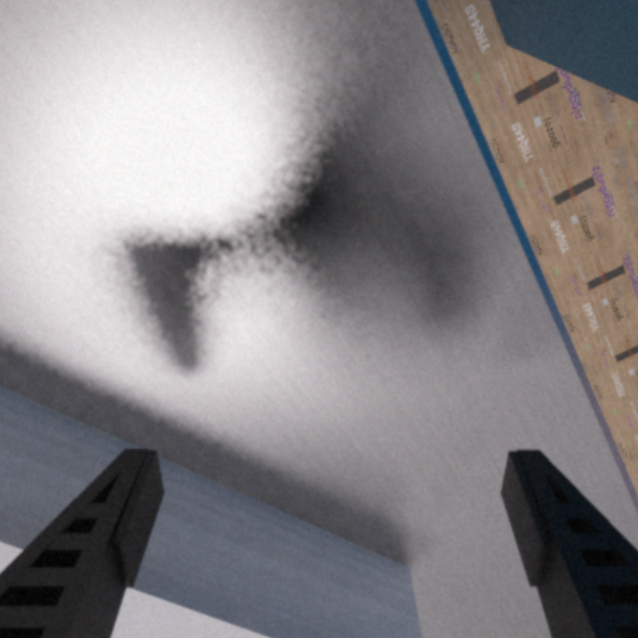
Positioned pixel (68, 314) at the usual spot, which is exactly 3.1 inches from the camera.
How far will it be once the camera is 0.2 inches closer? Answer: 2.9 inches
